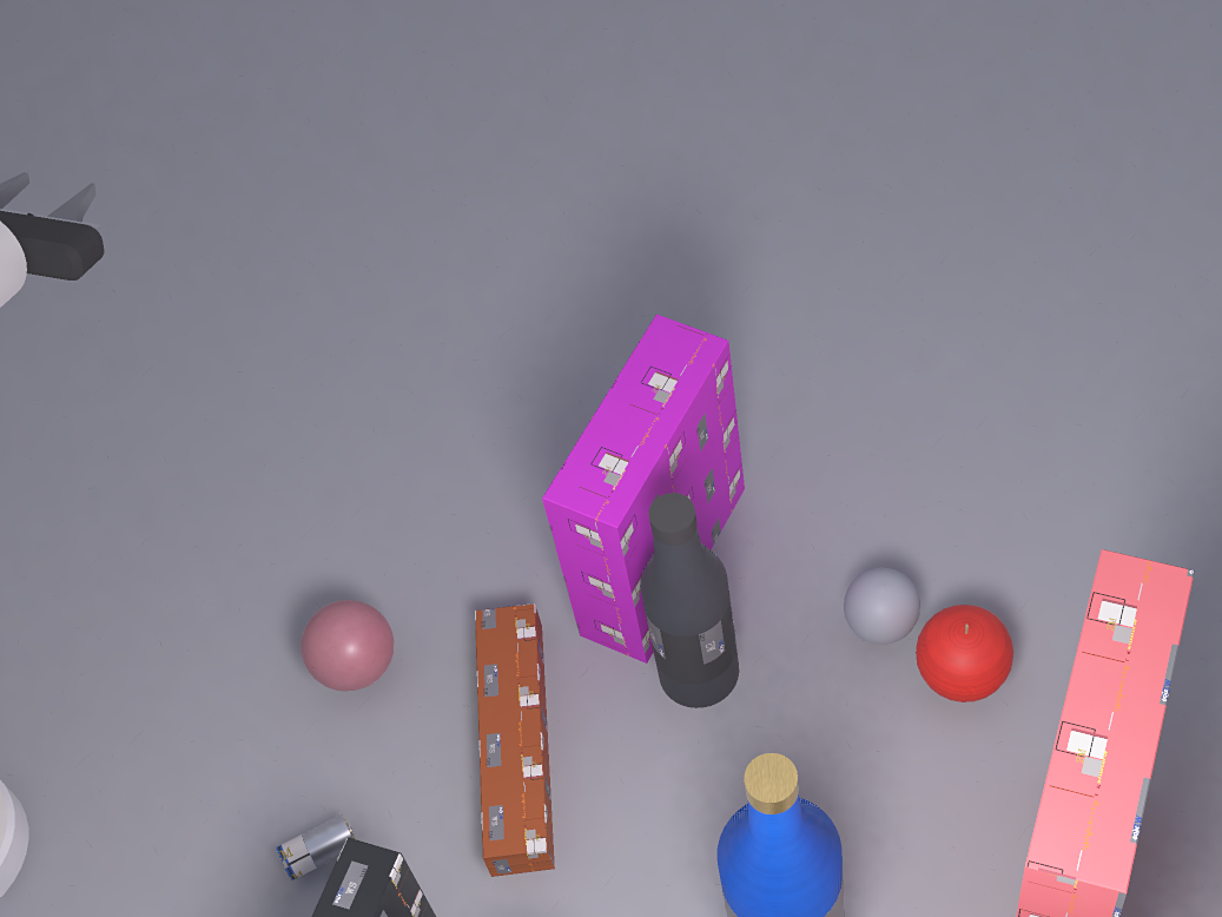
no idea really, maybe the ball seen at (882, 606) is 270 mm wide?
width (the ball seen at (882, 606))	55 mm
